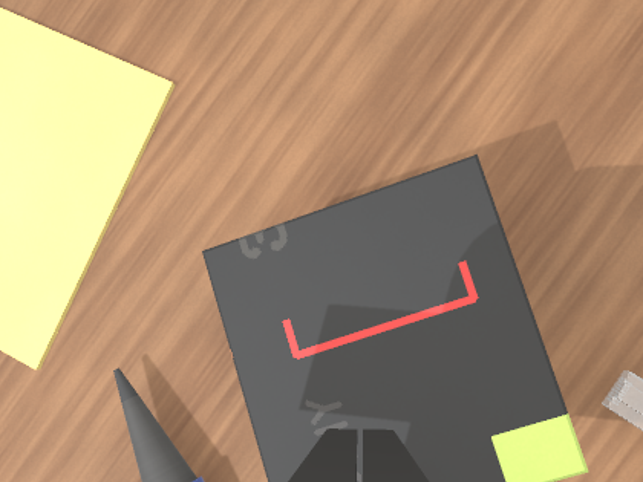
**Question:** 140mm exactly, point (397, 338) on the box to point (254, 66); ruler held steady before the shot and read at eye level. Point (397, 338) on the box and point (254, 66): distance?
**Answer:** 140mm

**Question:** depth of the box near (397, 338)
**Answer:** 160mm

